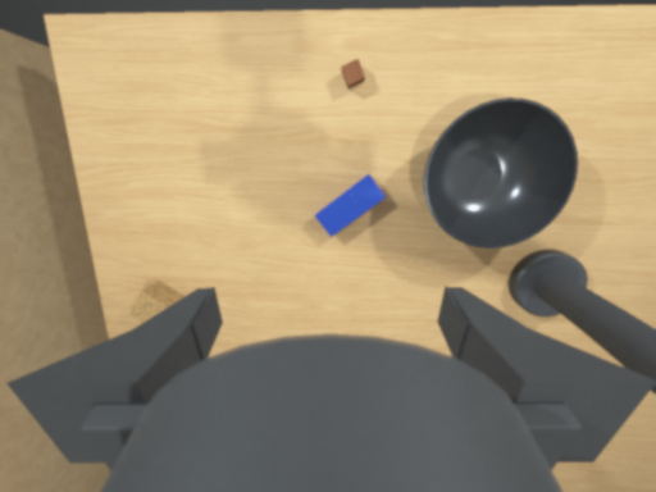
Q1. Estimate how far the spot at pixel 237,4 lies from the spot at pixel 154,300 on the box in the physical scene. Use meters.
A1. 1.043 m

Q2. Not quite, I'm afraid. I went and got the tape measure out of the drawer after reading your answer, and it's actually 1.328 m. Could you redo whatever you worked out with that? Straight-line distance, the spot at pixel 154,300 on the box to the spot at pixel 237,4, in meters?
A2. 1.328 m

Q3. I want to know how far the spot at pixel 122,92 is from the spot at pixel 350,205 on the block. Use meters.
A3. 0.41 m

